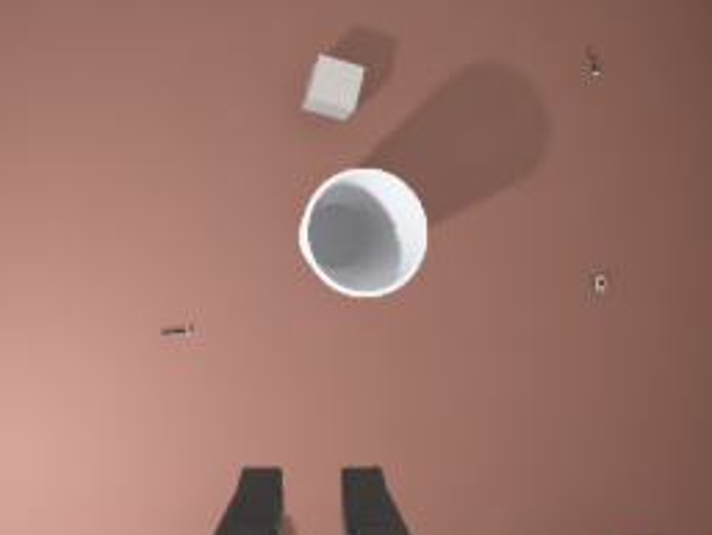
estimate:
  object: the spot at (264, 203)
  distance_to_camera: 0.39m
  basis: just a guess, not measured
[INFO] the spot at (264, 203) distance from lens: 0.48m
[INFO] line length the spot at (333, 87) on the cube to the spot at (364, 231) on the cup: 0.12m
